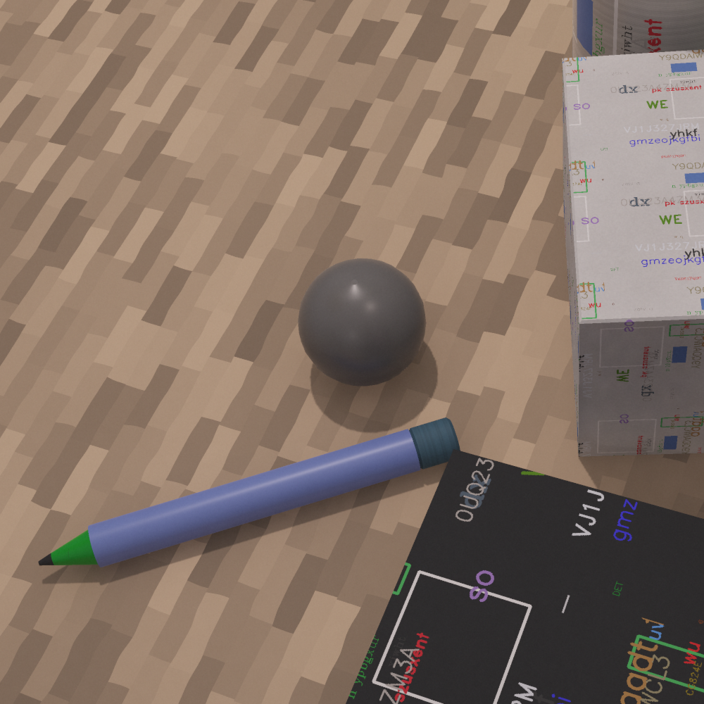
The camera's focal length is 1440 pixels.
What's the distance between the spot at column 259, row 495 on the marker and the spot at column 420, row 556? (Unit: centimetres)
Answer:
6.3cm.
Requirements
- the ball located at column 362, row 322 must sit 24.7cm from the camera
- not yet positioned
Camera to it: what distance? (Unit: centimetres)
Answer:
48.9cm.
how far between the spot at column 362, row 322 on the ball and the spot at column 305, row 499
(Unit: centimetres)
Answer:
6.3cm.
